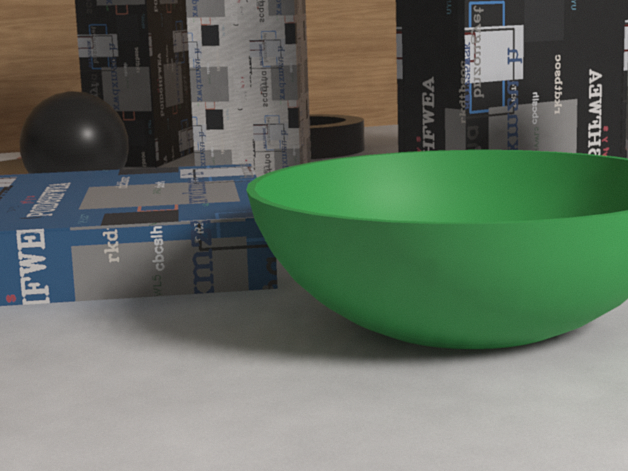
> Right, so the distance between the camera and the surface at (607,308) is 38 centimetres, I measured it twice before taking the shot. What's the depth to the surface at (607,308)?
38 centimetres
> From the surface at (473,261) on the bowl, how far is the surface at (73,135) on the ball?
40.6 centimetres
